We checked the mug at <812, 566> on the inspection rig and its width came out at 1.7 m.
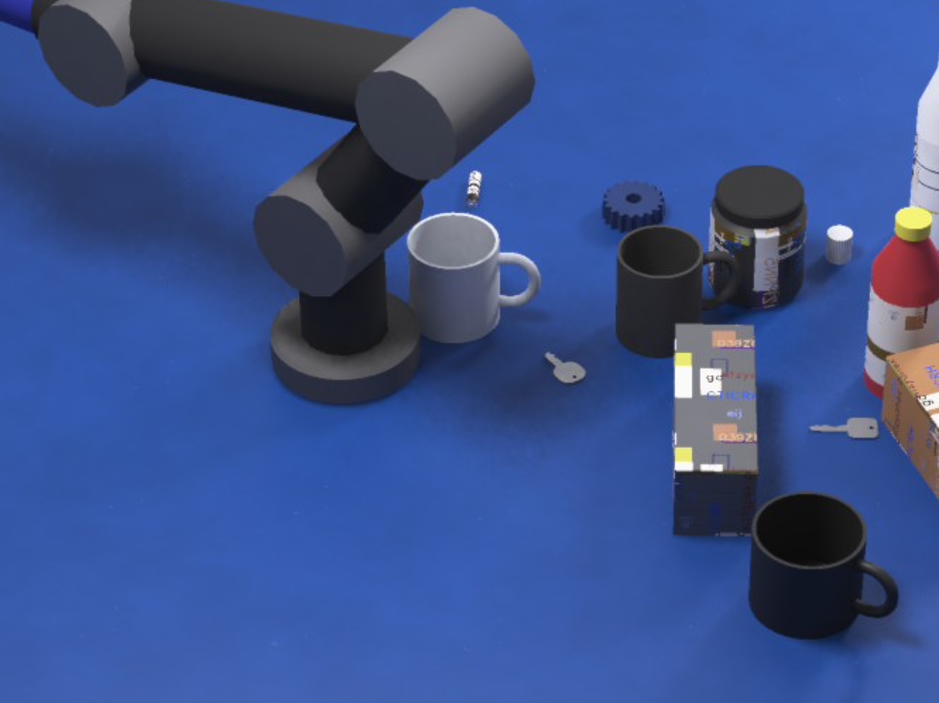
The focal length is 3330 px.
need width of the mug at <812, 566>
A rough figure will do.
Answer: I think there's been a mix-up: it looks like 0.1 m, not 1.7 m.
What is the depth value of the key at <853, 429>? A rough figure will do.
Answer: about 2.8 m
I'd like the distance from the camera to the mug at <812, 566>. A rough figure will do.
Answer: about 2.6 m
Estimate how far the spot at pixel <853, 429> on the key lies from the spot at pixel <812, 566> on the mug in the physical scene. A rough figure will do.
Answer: about 0.3 m
